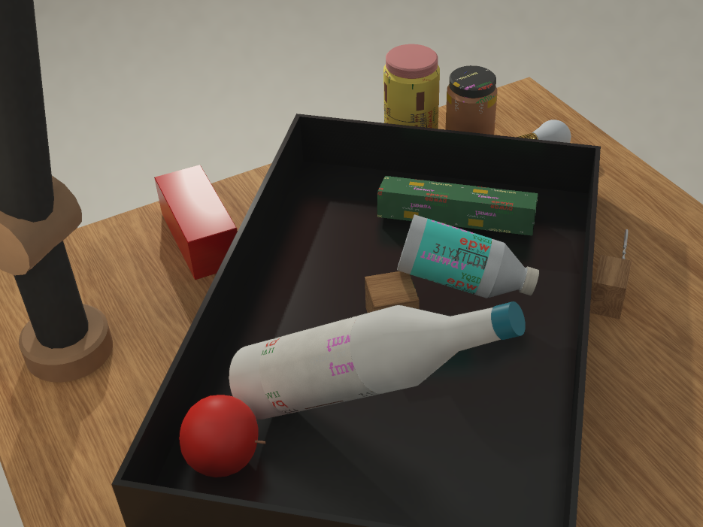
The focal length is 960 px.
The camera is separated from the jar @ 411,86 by 127 centimetres.
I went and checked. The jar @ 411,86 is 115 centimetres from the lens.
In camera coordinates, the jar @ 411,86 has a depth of 115 centimetres.
